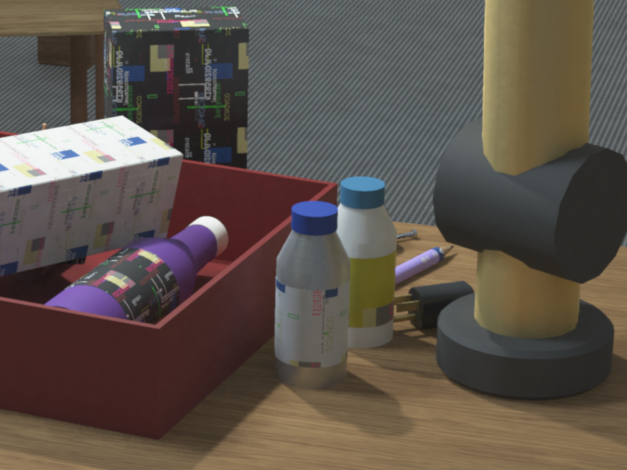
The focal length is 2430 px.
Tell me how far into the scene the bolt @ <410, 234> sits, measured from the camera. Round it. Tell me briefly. Approximately 185 cm.
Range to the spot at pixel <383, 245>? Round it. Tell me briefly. Roughly 163 cm.
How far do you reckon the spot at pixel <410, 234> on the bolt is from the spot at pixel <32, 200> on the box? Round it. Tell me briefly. roughly 37 cm
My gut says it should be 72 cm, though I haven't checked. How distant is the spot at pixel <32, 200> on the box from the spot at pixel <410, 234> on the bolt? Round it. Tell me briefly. Around 37 cm, point to point.
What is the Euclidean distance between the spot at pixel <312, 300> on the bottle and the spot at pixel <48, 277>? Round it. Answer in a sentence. My estimate is 27 cm.
